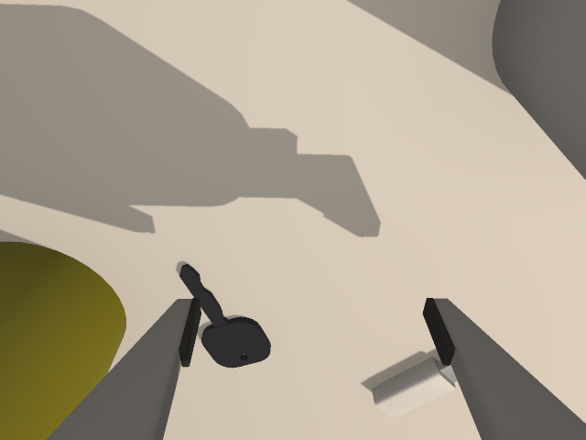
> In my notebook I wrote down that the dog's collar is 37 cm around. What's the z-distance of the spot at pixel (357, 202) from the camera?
13.9 cm
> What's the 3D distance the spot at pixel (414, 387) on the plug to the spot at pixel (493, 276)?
6.2 cm
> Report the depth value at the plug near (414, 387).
18 cm
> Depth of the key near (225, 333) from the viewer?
17 cm
